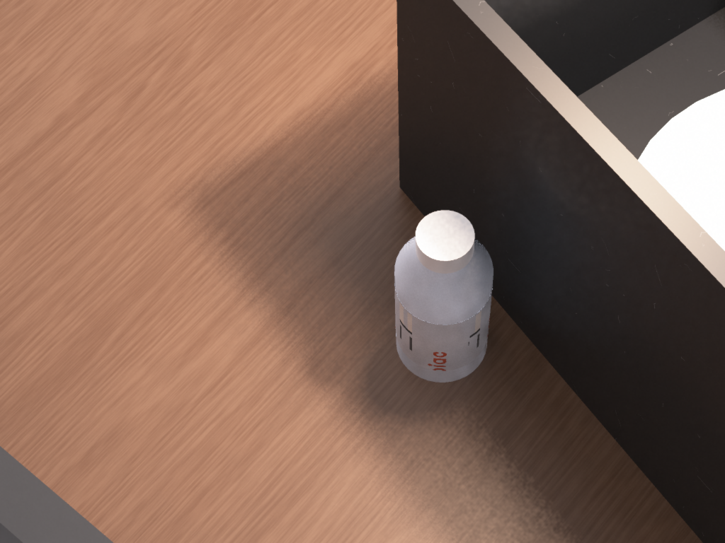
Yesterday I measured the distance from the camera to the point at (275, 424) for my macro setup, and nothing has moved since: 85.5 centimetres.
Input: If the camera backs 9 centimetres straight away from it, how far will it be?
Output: 94.5 centimetres
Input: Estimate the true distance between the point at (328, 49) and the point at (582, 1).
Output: 18.7 centimetres
